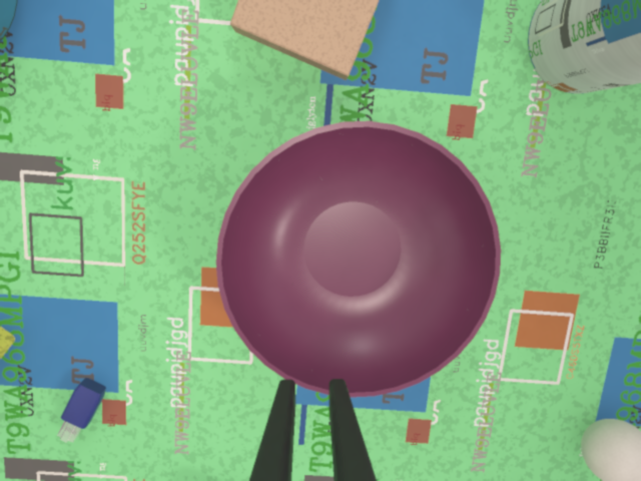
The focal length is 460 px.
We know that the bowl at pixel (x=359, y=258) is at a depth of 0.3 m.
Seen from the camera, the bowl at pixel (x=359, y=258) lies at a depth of 0.3 m.
